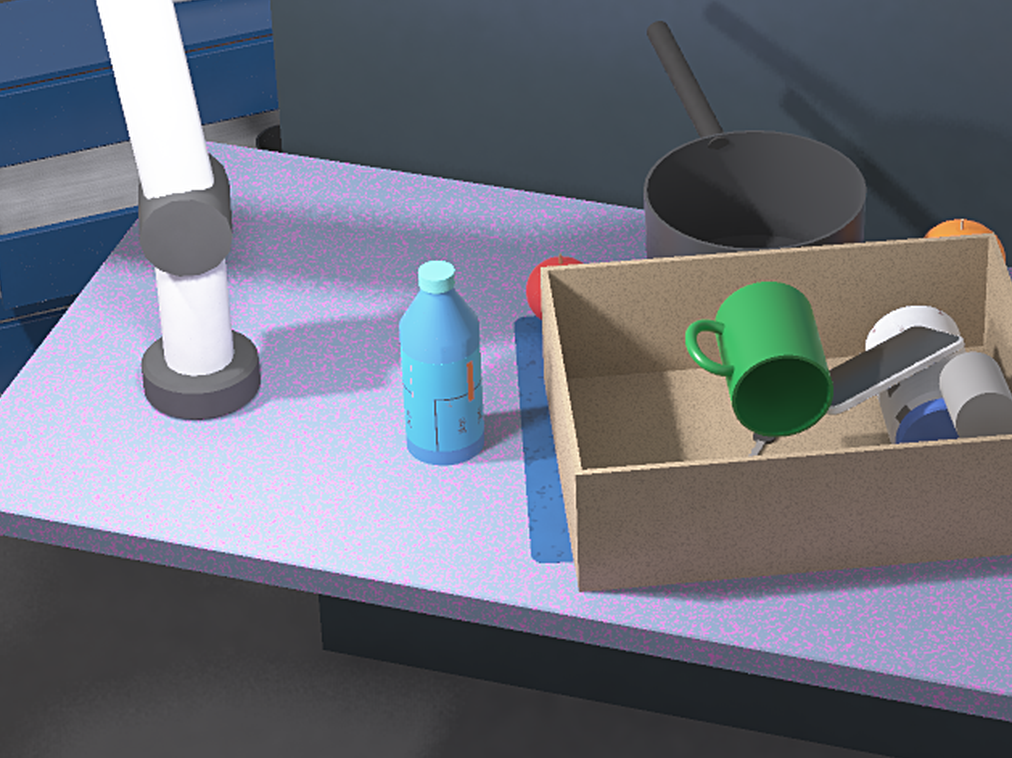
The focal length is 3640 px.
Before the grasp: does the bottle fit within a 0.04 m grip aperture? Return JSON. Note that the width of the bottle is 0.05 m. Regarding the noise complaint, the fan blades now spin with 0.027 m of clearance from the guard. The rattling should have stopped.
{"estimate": false}

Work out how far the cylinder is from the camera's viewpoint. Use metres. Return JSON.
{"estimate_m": 2.28}

